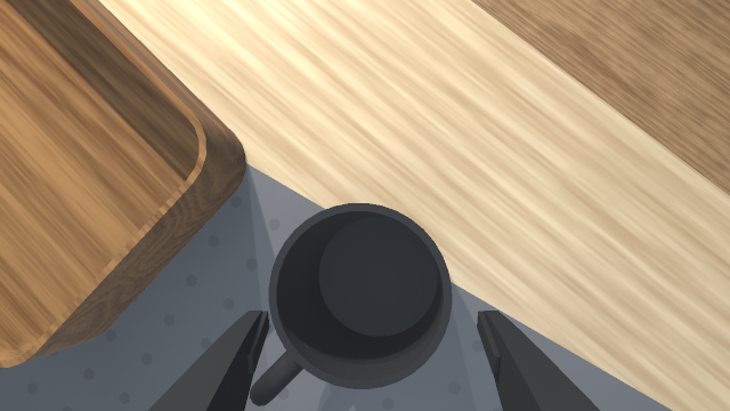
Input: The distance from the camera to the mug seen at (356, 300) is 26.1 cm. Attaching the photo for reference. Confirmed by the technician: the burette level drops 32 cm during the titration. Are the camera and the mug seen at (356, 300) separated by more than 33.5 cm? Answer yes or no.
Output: No.
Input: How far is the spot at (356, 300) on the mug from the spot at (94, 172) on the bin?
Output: 16.4 cm
